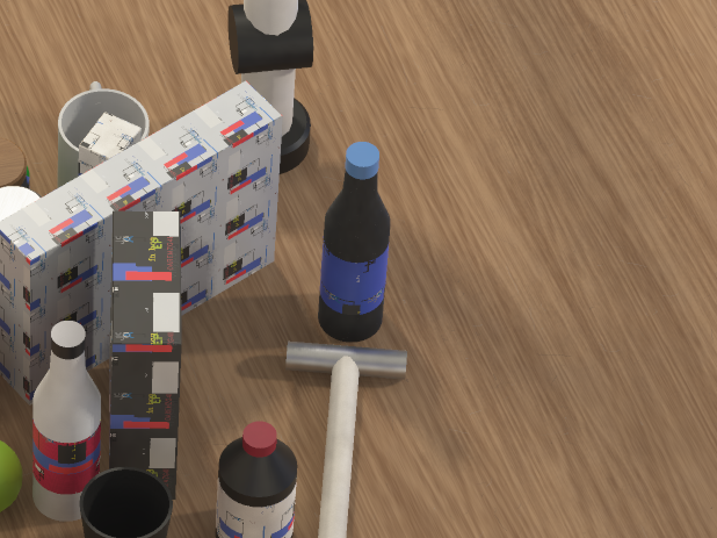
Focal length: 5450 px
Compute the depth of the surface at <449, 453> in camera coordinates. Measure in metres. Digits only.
4.96

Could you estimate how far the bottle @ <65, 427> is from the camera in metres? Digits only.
4.78

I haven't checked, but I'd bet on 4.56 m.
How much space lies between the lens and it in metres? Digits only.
4.78

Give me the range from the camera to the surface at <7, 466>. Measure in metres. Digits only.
4.85

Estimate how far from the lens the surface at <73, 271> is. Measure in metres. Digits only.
4.87

